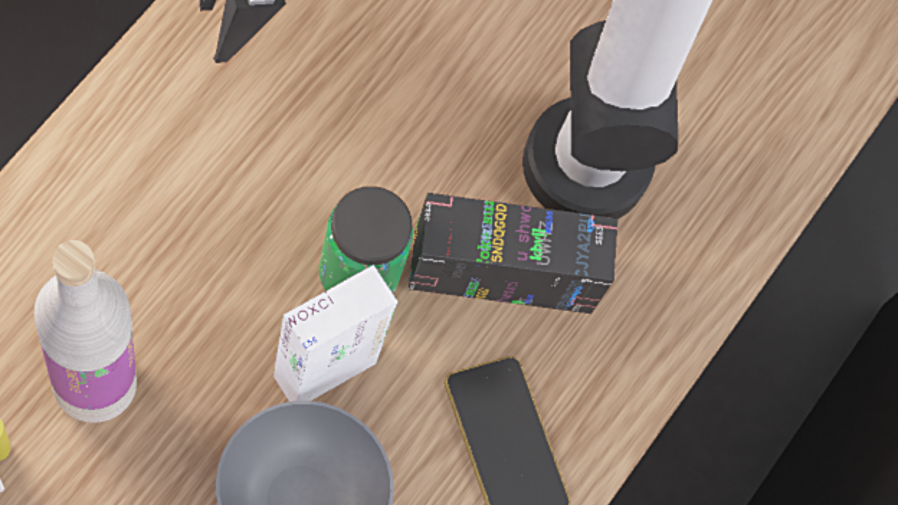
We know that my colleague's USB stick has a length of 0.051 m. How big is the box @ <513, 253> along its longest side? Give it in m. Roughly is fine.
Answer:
0.2 m.
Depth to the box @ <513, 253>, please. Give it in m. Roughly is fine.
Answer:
1.5 m.
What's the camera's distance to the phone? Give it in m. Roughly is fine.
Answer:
1.5 m.
